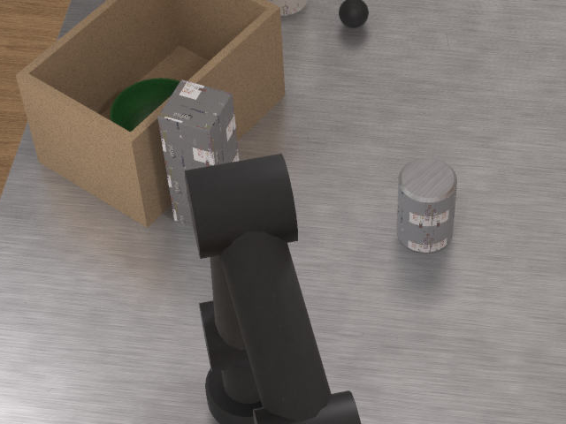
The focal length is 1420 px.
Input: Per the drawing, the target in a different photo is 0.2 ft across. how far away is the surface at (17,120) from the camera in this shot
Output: It's roughly 9.5 ft from the lens.
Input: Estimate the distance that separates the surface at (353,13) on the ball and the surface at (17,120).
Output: Roughly 3.4 ft.
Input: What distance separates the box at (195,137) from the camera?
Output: About 5.7 ft from the camera.
